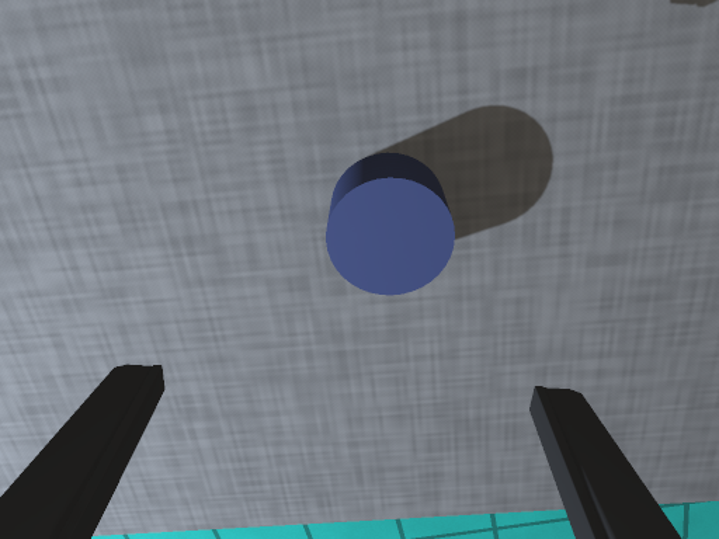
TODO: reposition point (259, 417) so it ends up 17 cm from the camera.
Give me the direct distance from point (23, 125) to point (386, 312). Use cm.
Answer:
roughly 13.3 cm
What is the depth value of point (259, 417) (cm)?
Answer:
roughly 23.5 cm
